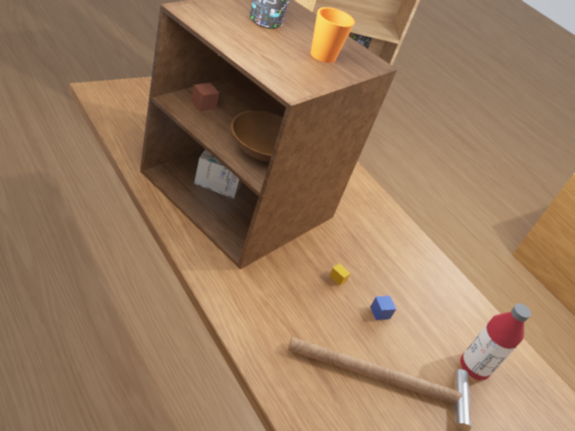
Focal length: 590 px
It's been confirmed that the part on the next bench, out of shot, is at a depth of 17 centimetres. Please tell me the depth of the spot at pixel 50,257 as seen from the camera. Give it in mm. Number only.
2016
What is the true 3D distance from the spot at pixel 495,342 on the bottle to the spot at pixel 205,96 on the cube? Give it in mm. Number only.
705
